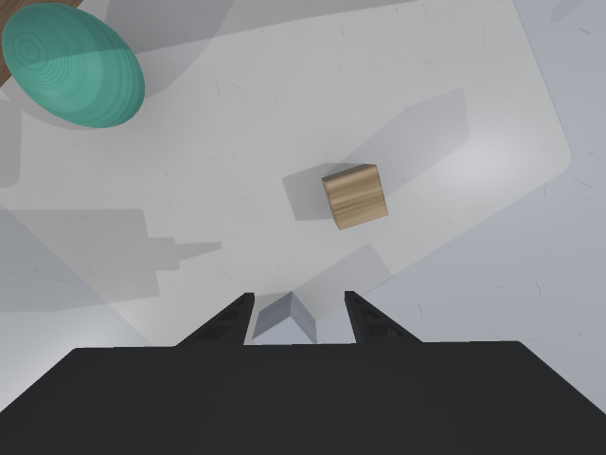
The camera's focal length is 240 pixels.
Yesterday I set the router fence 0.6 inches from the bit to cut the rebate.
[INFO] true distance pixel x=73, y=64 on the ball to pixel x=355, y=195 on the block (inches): 6.1
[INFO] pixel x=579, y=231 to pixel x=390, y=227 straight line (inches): 5.9
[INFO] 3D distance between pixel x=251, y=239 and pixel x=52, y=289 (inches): 6.9
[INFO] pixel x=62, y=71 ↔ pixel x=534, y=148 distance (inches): 11.2
